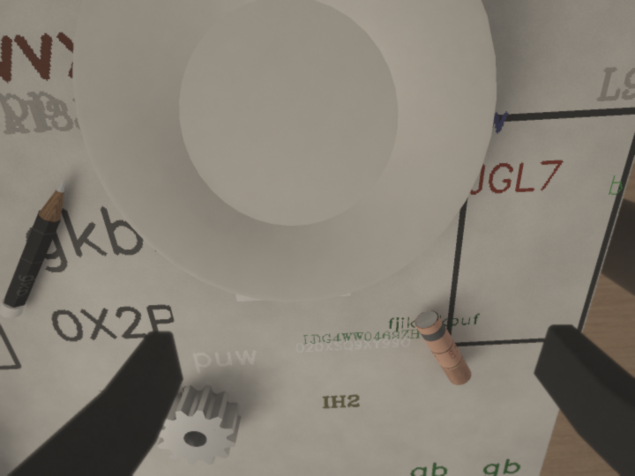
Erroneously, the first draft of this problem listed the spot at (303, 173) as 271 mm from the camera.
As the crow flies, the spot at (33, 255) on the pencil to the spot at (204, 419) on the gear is 131 mm.
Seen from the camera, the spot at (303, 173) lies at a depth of 175 mm.
